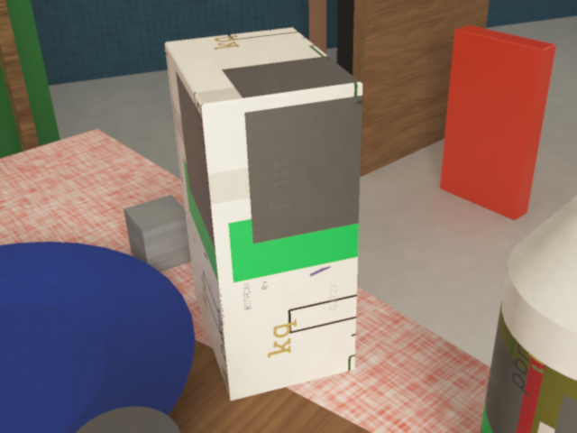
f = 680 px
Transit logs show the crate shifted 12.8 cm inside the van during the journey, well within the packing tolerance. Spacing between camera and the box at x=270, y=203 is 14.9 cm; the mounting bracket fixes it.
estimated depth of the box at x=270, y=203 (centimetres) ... 14.9
